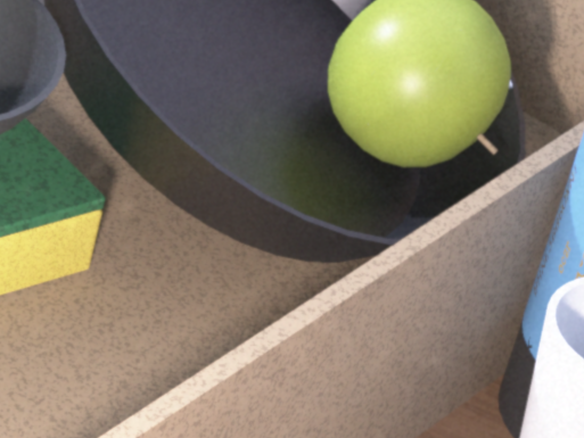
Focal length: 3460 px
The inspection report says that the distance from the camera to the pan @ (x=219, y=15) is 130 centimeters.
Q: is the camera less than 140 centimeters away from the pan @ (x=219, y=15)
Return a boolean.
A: True
